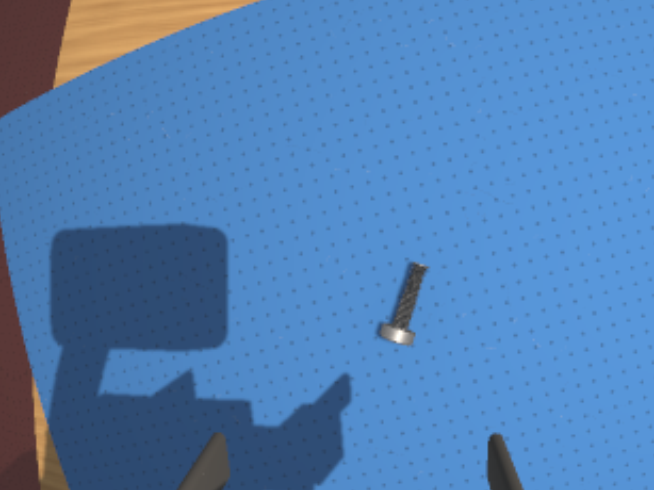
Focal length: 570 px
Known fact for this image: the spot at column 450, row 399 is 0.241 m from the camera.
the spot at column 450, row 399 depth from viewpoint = 0.241 m
